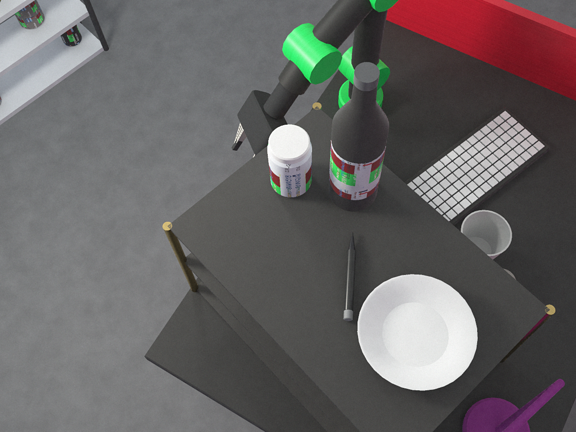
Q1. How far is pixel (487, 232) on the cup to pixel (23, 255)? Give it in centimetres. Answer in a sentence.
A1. Pixel (487, 232) on the cup and pixel (23, 255) are 139.9 cm apart.

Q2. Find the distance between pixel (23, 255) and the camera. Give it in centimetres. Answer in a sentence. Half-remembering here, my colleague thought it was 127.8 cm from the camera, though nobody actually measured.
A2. Along the camera's viewing axis, pixel (23, 255) is 209.9 cm out.

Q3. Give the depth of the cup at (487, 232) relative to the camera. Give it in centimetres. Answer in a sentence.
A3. The cup at (487, 232) is at a depth of 134.4 cm.

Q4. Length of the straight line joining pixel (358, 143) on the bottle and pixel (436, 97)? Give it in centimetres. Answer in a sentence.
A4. The vector from pixel (358, 143) on the bottle to pixel (436, 97) has a length of 66.7 cm.

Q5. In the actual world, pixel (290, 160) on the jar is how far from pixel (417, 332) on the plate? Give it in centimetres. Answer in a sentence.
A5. A string stretched from pixel (290, 160) on the jar to pixel (417, 332) on the plate would measure 30.3 cm.

